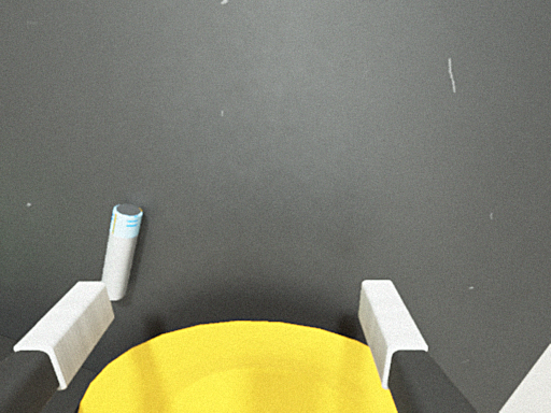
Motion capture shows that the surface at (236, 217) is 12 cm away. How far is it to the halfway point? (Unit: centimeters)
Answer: 6 cm.
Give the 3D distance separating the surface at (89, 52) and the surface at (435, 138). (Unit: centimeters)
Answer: 11.5 cm.
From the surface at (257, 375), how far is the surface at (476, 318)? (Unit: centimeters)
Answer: 10.1 cm.
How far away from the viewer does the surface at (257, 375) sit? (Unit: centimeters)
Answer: 14.9 cm.
